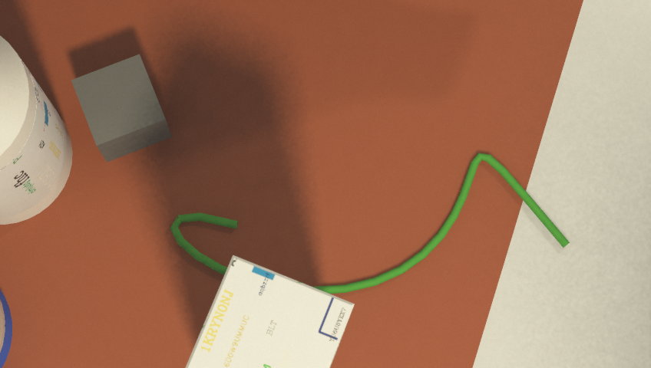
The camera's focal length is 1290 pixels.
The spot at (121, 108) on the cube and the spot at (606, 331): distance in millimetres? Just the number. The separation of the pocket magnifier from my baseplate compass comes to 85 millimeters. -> 230
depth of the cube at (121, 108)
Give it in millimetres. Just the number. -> 548
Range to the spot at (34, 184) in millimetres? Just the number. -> 532
